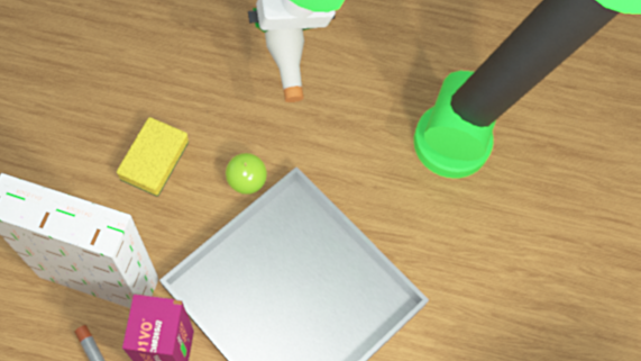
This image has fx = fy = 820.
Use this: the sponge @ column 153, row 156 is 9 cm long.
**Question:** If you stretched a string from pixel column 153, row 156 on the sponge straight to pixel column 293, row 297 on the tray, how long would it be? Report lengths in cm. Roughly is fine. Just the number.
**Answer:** 25

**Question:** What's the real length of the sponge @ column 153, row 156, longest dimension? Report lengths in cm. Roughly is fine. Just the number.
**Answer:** 9

